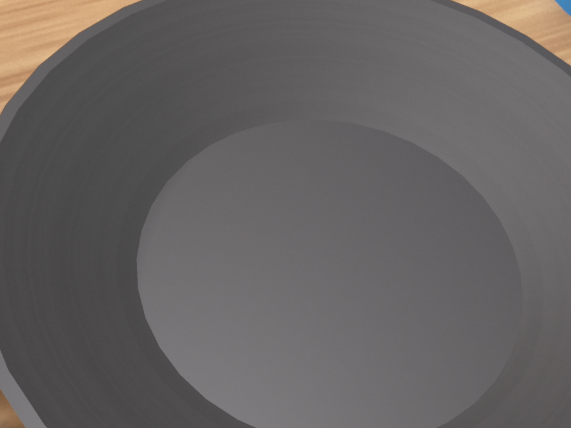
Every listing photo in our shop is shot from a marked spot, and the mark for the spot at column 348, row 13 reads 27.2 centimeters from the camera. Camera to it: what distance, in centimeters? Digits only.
27.2
